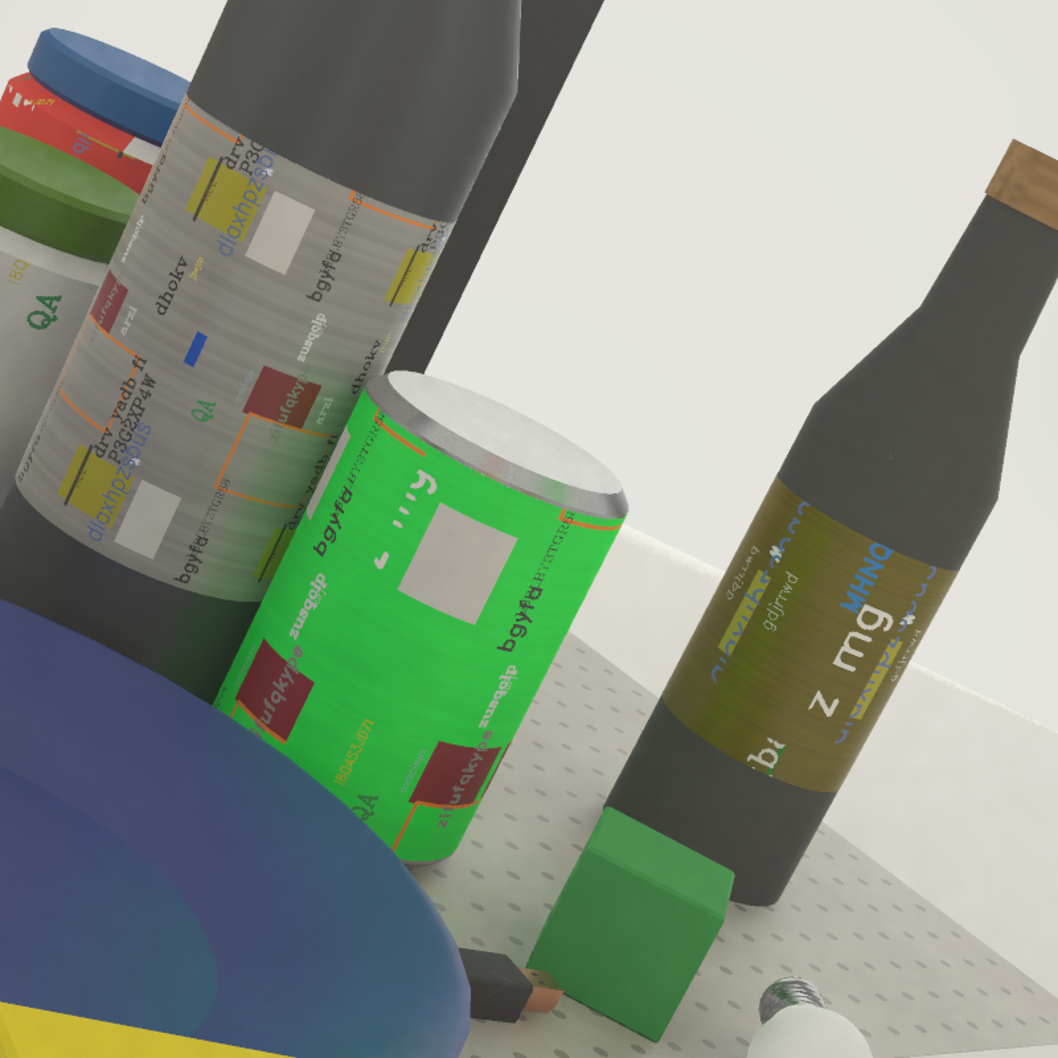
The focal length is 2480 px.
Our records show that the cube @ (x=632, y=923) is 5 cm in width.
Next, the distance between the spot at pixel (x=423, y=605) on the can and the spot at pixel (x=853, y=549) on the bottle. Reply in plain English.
20.6 cm
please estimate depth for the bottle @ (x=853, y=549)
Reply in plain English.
That's 93.4 cm.
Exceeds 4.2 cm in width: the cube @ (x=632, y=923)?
yes
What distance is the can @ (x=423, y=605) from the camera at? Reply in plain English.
The depth is 80.3 cm.
